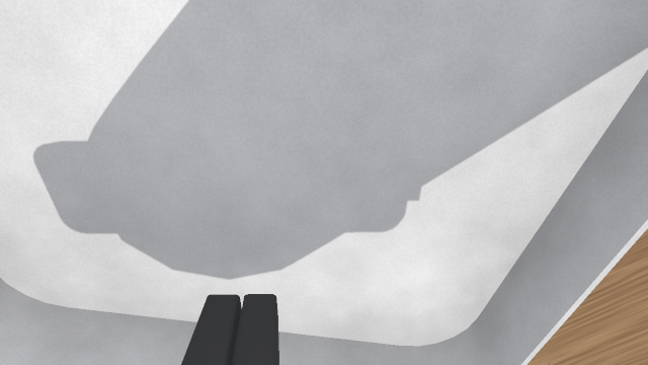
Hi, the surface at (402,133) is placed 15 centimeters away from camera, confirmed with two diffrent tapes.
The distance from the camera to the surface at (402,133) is 15 centimeters.
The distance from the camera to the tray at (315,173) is 16 centimeters.
